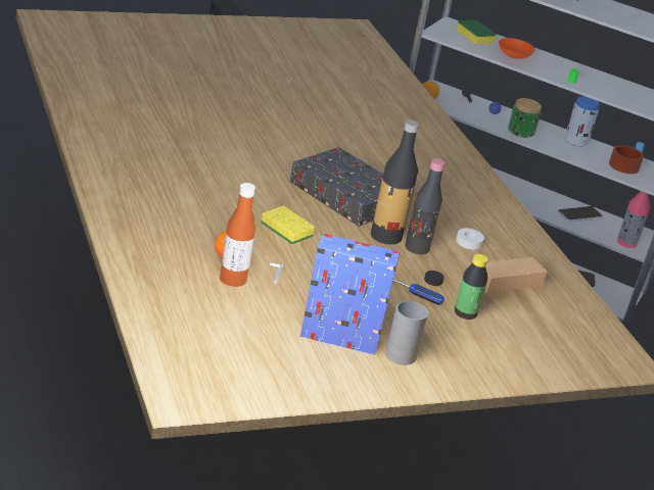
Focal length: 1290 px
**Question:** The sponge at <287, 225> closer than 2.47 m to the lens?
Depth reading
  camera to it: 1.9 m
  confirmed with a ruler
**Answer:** Yes

